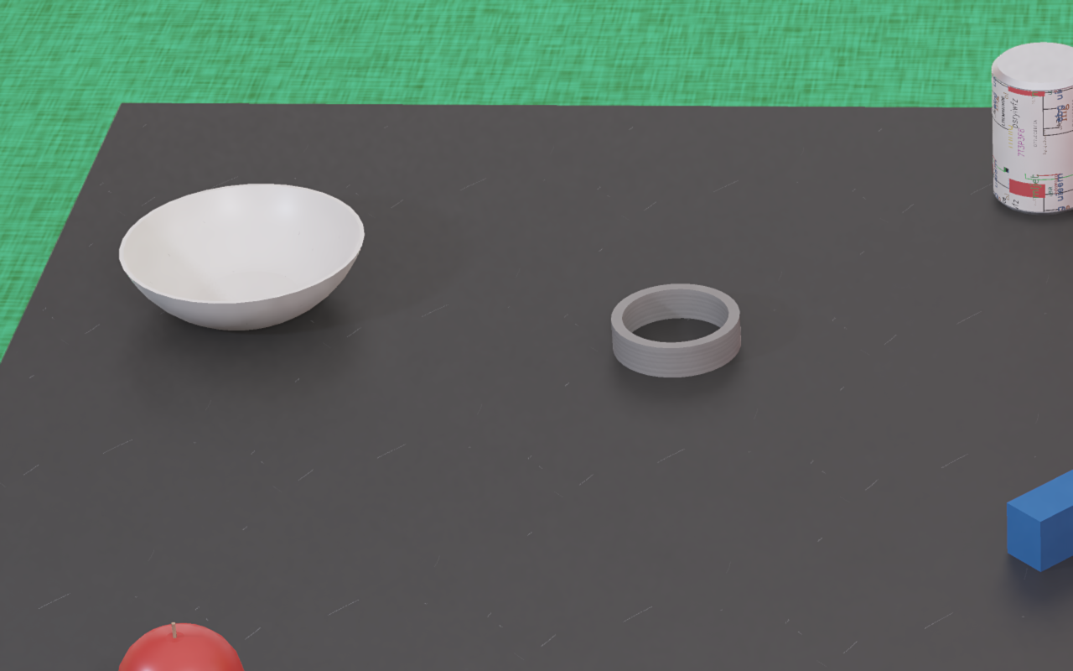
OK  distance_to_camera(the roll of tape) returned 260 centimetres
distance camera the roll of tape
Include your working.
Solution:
Distance = 260.0 cm, as given
So the depth is 260.0 cm.
